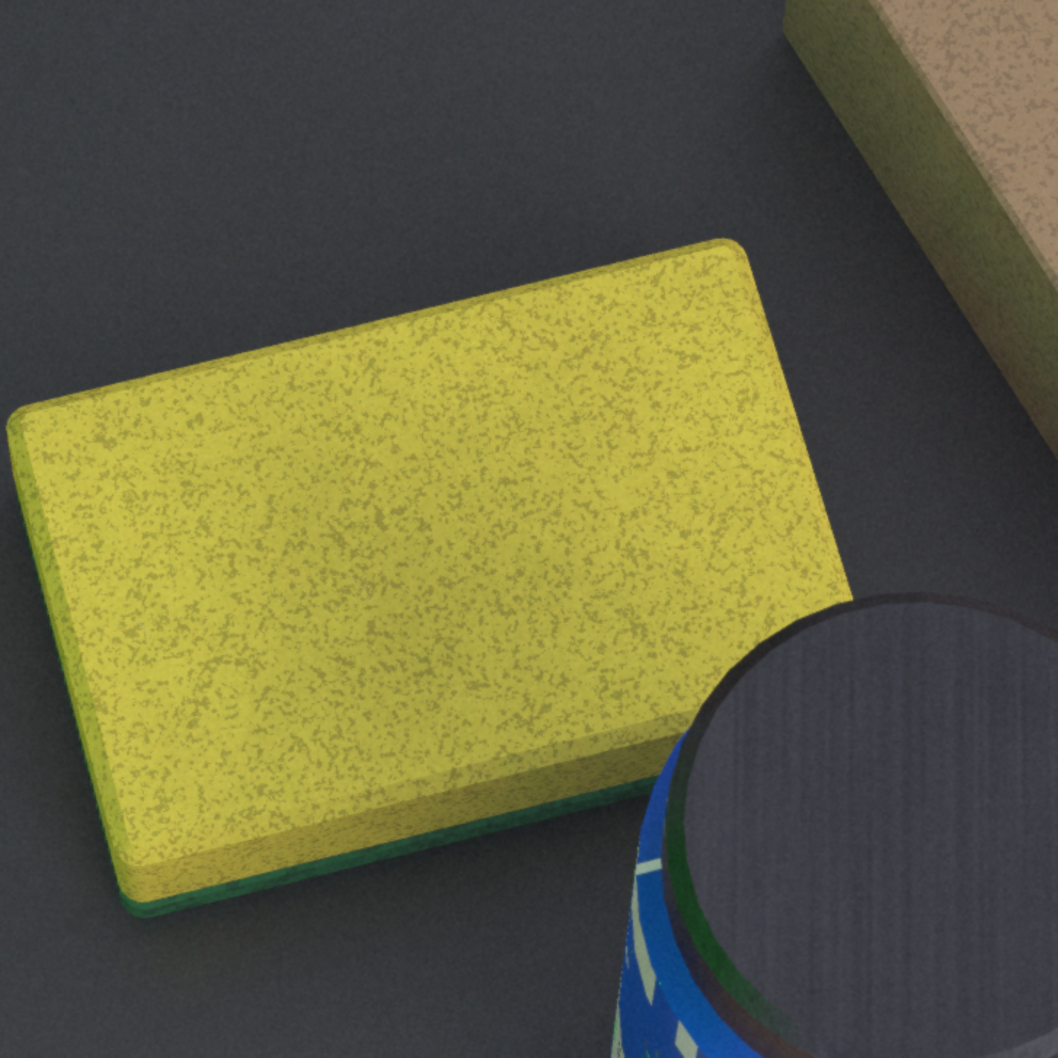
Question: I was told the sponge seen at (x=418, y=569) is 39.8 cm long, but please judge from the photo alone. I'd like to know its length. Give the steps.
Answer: Distance from the camera ~ 79.1 cm
Edges: (62, 668), (815, 480)
Apparent size = sqrt((815 - 62)**2 + (668 - 480)**2) = 776 px
Focal length ~ 6120 px
Actual size = distance from the camera * apparent size / focal length = 79.1 * 776 / 6120 = 10.0 cm
